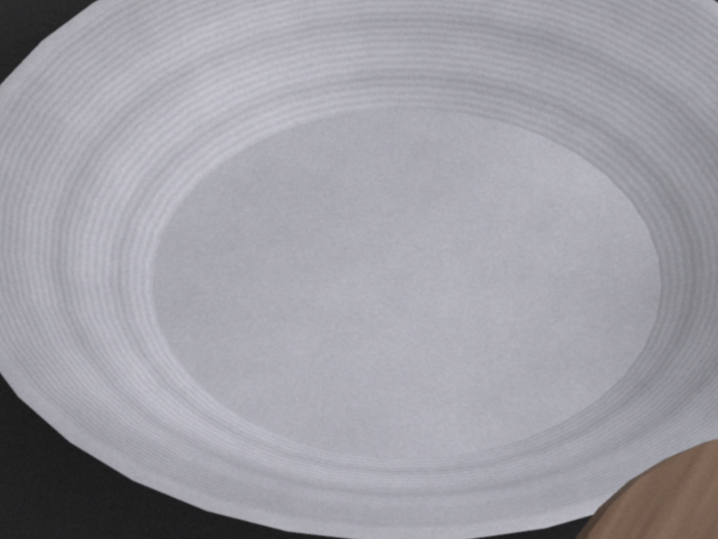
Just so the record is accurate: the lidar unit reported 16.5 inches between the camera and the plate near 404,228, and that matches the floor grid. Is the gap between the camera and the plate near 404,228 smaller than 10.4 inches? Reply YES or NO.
NO
